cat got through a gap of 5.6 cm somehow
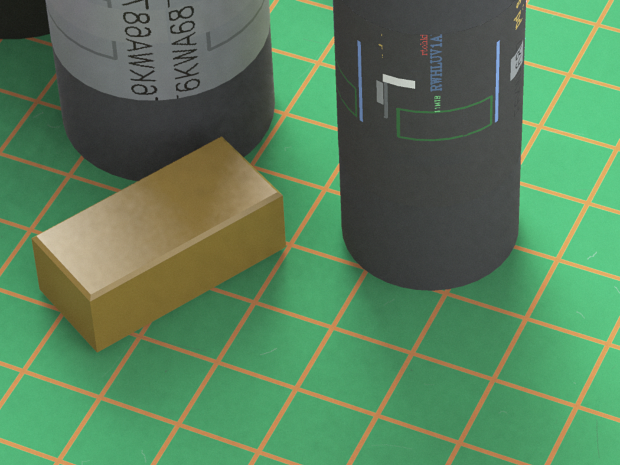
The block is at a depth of 88.5 cm.
